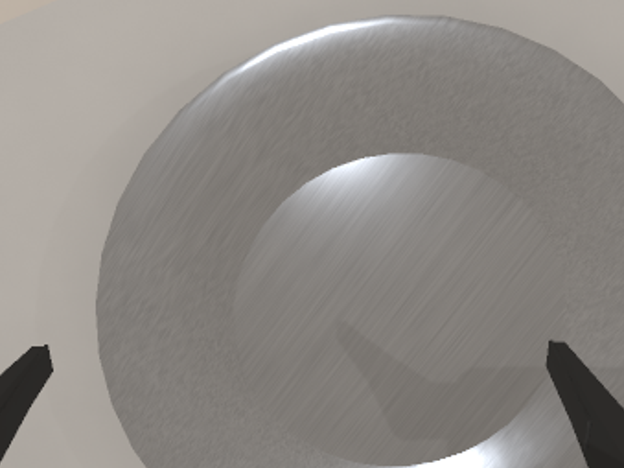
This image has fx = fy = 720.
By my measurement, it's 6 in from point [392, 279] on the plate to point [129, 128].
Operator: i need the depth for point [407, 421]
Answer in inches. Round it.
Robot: 15 in
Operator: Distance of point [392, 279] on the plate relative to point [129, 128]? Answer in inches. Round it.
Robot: 6 in
